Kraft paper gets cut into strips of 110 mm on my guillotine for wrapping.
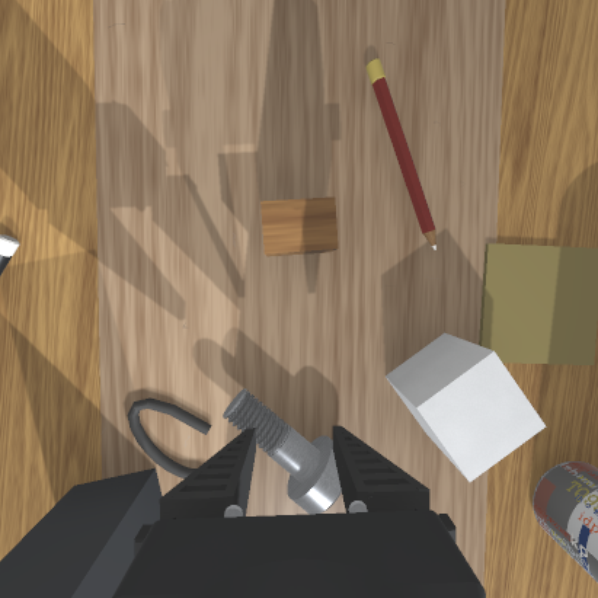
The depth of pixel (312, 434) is 203 mm.
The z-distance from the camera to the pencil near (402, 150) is 183 mm.
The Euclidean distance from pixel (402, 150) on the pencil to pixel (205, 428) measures 203 mm.
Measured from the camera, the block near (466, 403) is 157 mm away.
